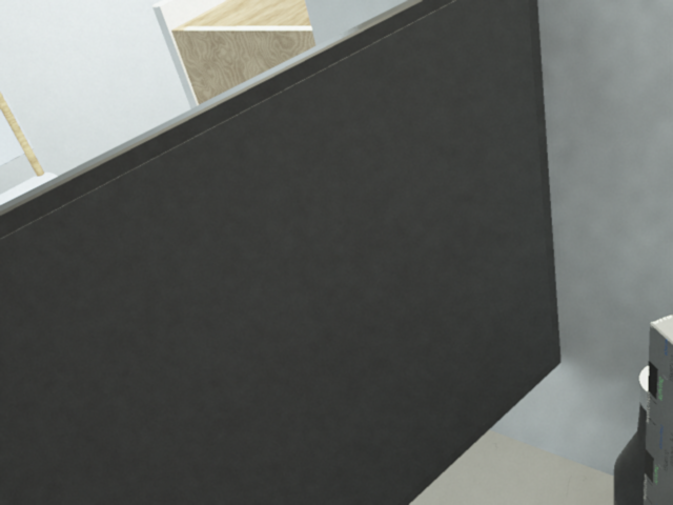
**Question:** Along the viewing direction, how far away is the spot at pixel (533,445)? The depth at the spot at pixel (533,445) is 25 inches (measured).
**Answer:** 25 inches

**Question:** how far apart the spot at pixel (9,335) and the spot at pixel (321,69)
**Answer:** roughly 6.6 inches

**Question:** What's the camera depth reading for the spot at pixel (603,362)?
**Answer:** roughly 20.5 inches

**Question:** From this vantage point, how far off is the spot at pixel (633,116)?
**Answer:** roughly 15.5 inches

